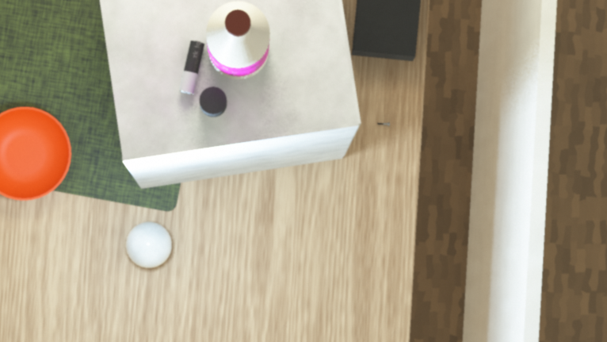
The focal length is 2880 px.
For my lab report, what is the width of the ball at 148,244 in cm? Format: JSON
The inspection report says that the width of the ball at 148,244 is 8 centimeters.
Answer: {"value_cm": 8}
